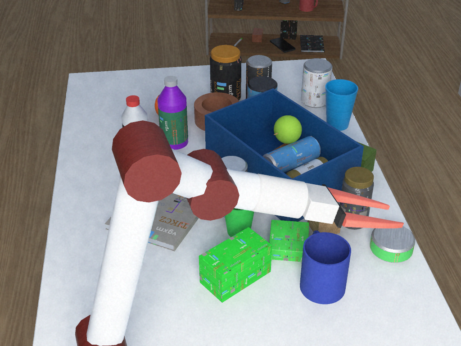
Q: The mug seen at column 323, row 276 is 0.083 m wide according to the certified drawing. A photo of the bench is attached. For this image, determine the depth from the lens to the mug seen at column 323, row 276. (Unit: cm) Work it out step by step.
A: Actual size = 8.3 cm (from the question)
Opposite edges: (301, 264), (348, 271)
Apparent size = √((348 − 301)² + (271 − 264)²) = 48 px
Focal length ≈ 680 px
Distance = focal length × actual size / apparent size = 680 × 8.3 / 48 = 117.6 cm
